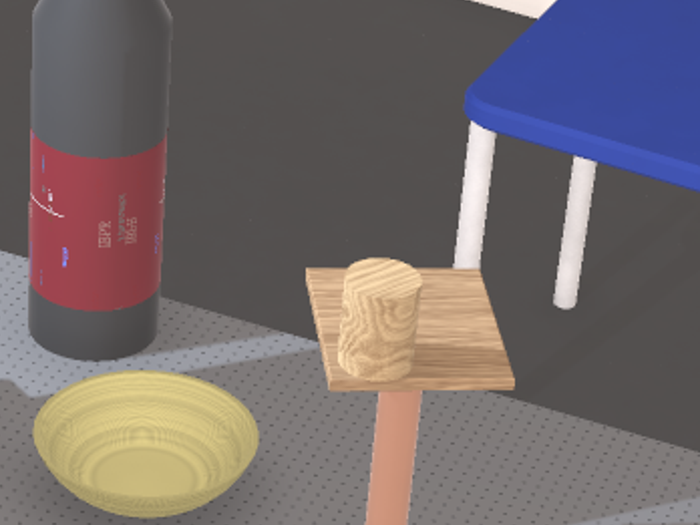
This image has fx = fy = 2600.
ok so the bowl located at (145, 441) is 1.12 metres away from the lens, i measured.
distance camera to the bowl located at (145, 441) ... 1.12 metres
